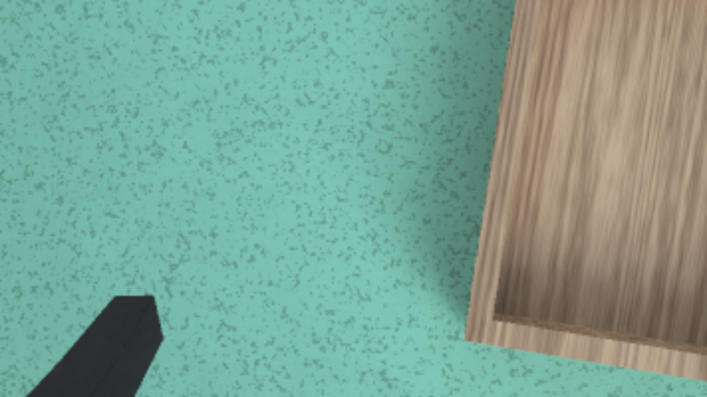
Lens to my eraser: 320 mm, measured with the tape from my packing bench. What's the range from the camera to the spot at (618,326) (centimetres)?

24.4 centimetres.

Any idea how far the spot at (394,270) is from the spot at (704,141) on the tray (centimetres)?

11.1 centimetres.

